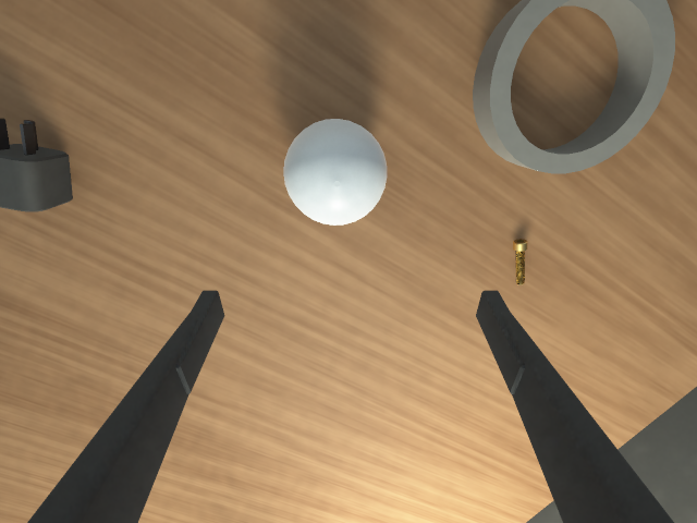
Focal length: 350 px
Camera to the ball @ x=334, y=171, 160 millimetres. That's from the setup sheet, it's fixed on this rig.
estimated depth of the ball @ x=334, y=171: 160 millimetres
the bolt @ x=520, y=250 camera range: 233 millimetres
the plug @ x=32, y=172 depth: 175 millimetres
